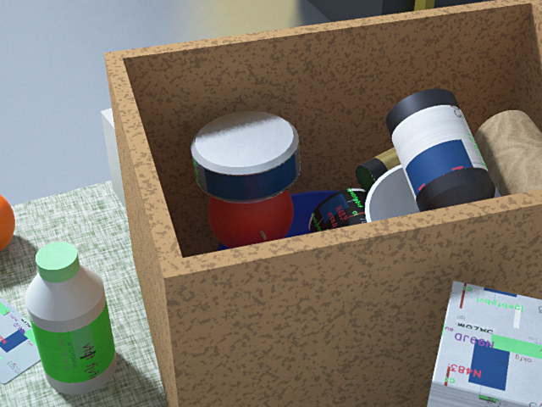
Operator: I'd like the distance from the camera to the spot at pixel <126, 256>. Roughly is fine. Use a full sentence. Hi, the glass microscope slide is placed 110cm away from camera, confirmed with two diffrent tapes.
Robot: Seen from the camera, the spot at pixel <126, 256> lies at a depth of 77cm.
